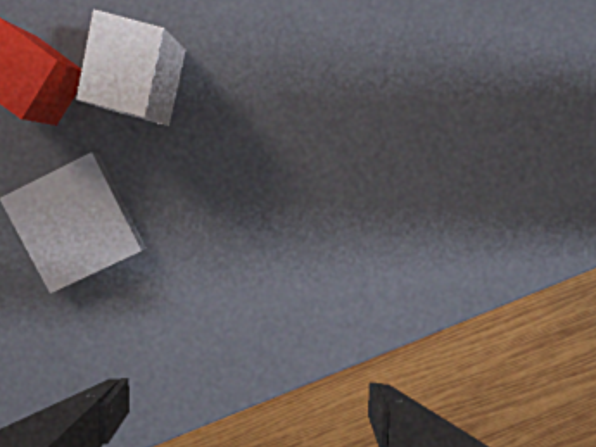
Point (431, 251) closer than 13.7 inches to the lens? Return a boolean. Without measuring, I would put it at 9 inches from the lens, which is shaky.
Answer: true
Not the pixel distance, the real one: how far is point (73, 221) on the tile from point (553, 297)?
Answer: about 40.8 inches
